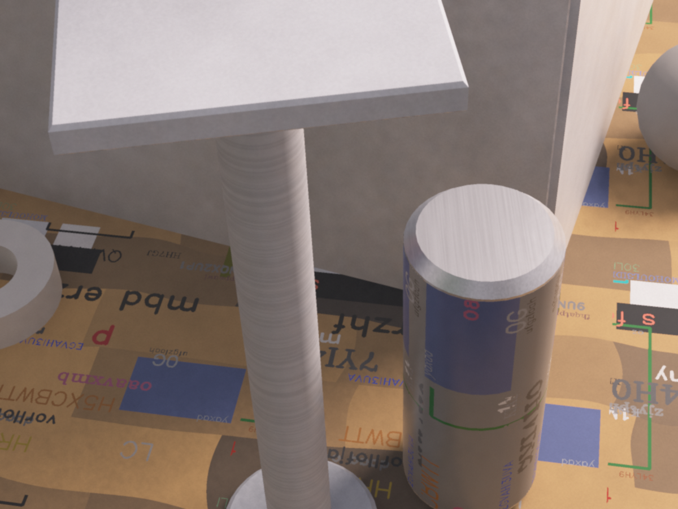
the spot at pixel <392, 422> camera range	522 millimetres.
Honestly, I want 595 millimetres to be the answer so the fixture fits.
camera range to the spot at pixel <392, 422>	522 millimetres.
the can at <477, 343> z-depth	408 millimetres.
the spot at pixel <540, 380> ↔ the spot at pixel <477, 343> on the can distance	42 millimetres.
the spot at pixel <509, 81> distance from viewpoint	469 millimetres.
